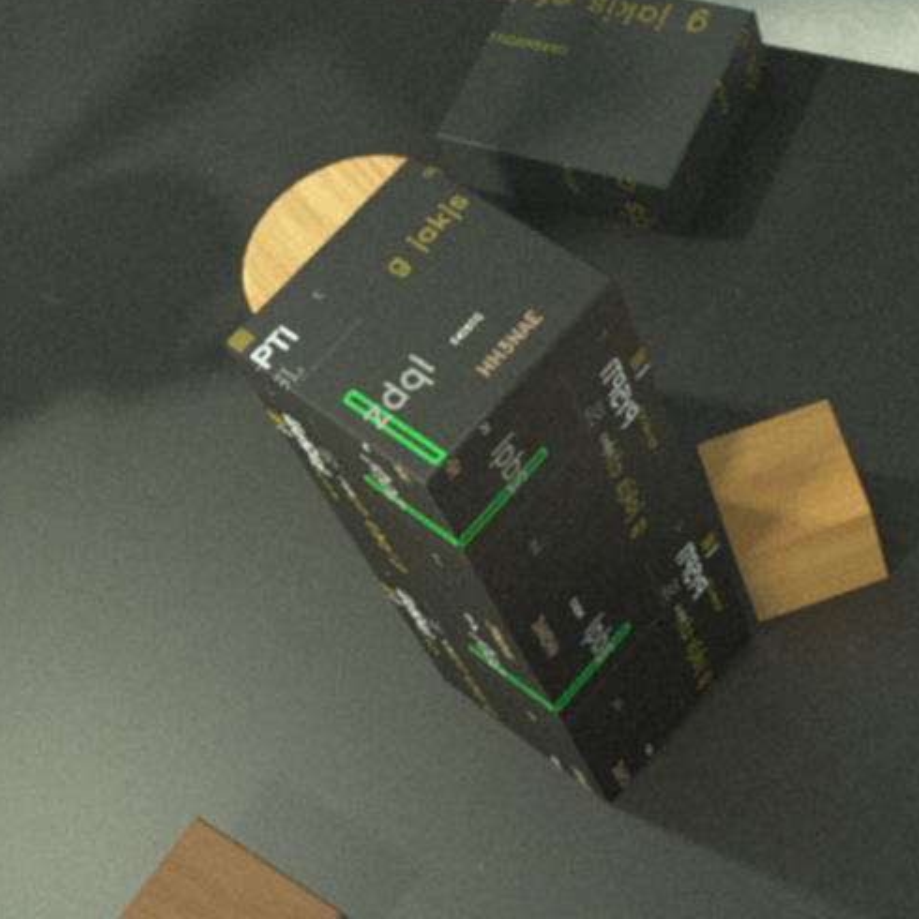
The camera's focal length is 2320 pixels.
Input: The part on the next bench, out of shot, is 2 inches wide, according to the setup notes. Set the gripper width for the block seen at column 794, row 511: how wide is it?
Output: 1.6 inches
